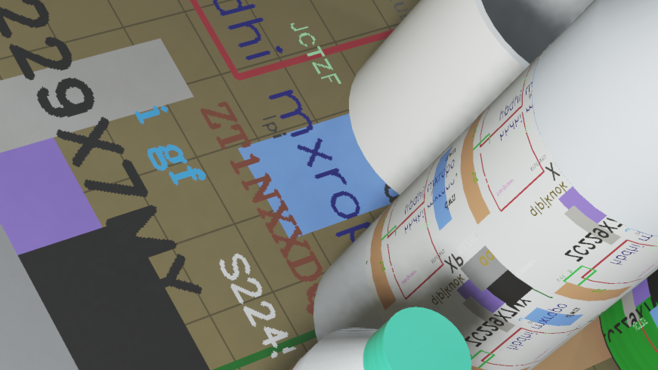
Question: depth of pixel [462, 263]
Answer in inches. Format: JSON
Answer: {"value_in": 26.8}

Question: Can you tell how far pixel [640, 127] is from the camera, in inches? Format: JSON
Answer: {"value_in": 24}

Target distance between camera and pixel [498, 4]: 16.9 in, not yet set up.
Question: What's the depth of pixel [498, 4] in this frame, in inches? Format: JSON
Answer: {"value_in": 32.3}

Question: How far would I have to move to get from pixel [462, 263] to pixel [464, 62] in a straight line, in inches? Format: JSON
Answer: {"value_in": 3.9}

